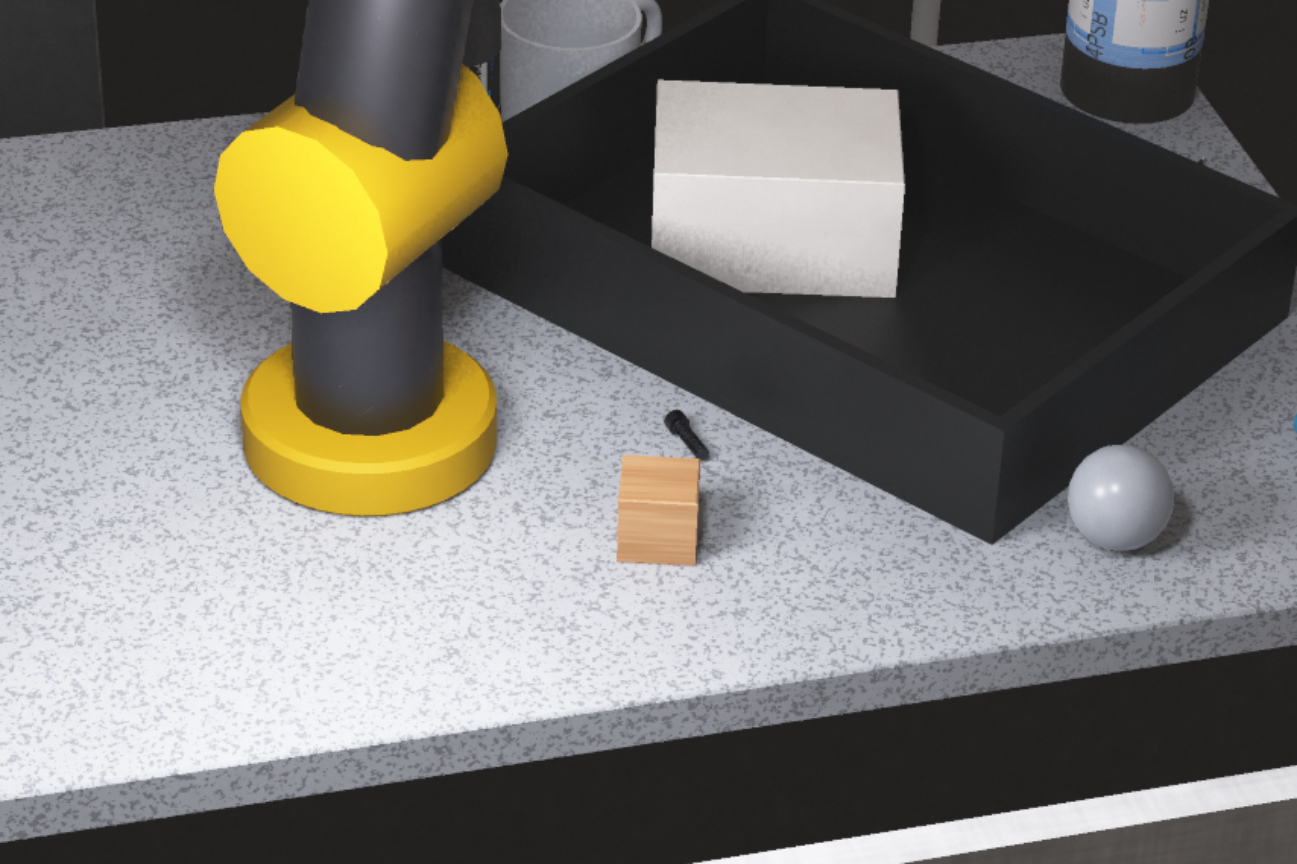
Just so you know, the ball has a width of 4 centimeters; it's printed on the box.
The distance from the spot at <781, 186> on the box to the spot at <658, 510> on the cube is 20 centimeters.
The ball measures 4 centimeters across.
